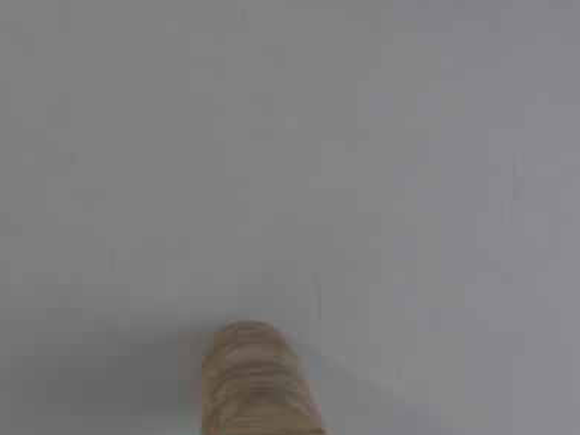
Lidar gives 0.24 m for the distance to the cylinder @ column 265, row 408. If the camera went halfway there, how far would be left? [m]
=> 0.12
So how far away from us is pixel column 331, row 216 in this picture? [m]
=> 0.329
